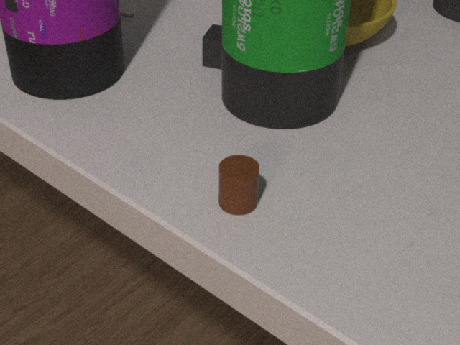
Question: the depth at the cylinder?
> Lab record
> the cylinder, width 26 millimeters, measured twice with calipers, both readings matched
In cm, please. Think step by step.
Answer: Real size = 2.6 cm (as stated)
Edges: (218, 185), (258, 185)
Size in pixels = 258 − 218 = 40 px
Focal length ≈ 720 px
Distance from the camera = focal length × real size ÷ size in pixels = 720 × 2.6 ÷ 40 = 46.8 cm
